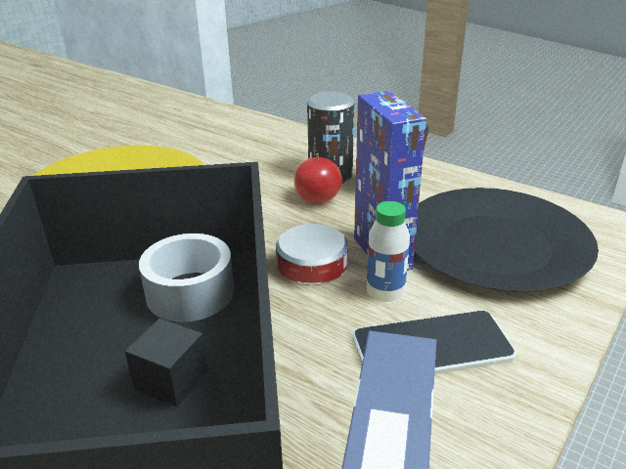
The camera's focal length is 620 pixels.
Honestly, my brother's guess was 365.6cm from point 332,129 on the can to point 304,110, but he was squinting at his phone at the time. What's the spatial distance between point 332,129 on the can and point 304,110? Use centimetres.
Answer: 218.7
